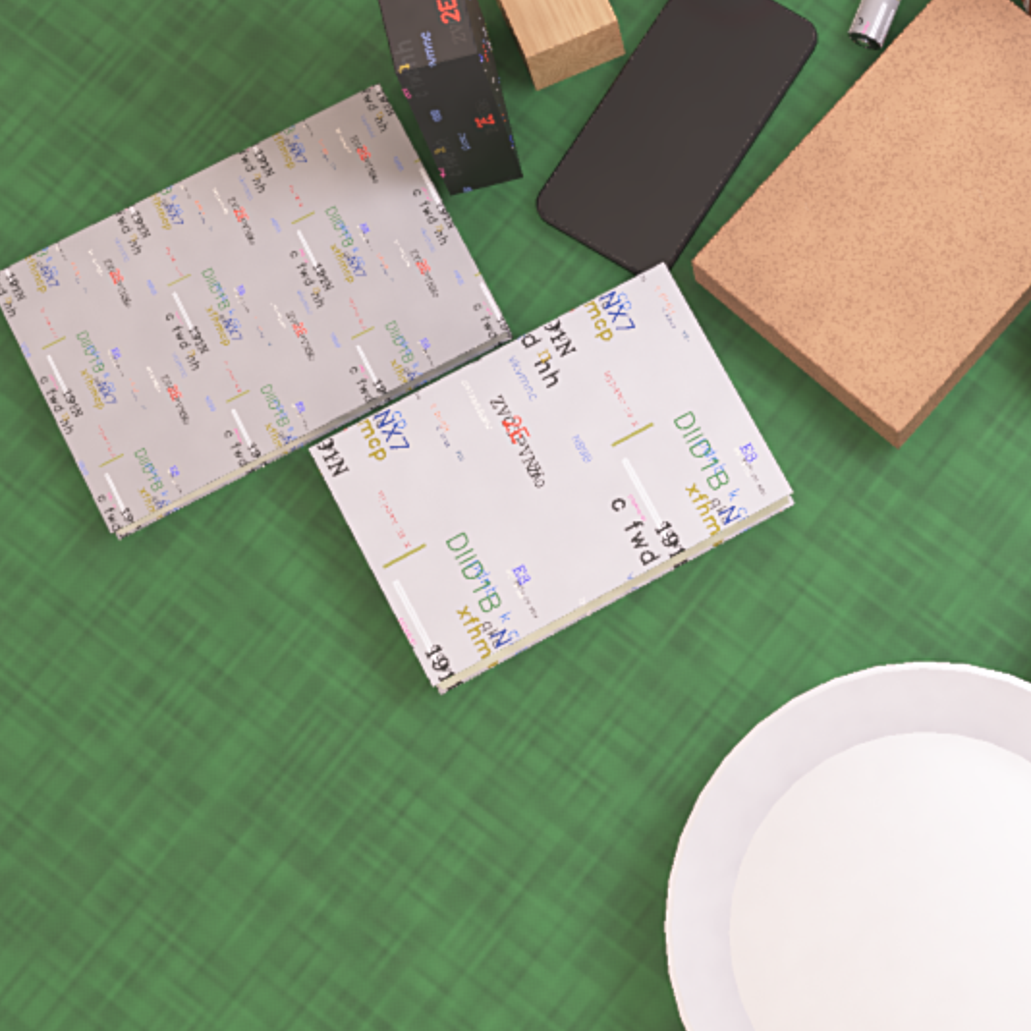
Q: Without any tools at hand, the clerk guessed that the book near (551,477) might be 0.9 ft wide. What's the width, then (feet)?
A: 0.4 ft, roughly.
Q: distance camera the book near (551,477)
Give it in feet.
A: 4.6 ft from the camera.
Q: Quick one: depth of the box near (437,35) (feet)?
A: Approximately 4.3 ft.
